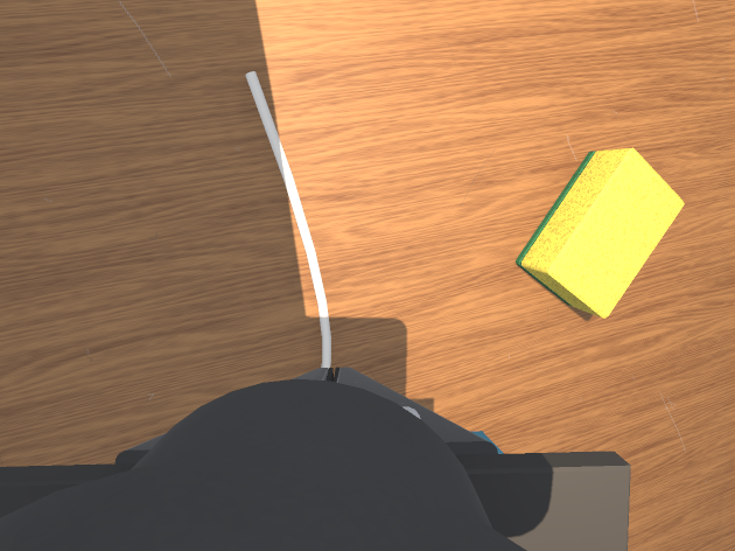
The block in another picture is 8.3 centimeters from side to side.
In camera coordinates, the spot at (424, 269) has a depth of 31.1 centimeters.
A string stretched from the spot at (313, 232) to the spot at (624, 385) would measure 30.2 centimeters.
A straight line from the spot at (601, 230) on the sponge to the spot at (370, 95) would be 17.6 centimeters long.
